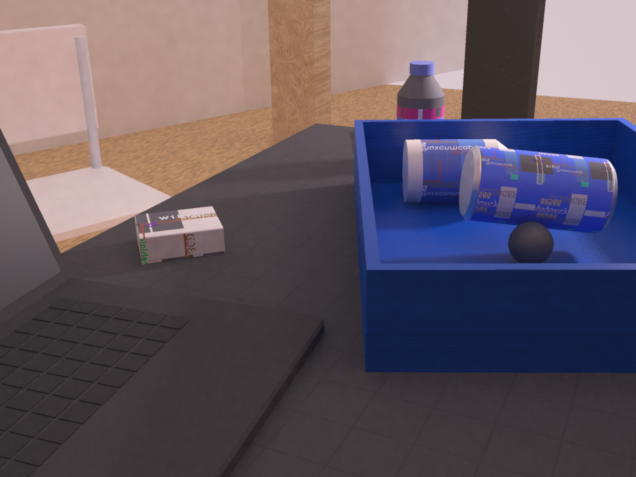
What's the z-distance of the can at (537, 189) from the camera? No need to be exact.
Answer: 62 centimeters
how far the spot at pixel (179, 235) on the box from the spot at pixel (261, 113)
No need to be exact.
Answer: 416 centimeters
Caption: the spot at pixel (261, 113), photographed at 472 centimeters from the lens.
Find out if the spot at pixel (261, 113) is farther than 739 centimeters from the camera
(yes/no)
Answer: no
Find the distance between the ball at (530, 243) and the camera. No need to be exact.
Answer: 61 centimeters
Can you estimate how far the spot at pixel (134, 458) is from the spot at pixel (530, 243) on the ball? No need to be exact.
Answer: 37 centimeters
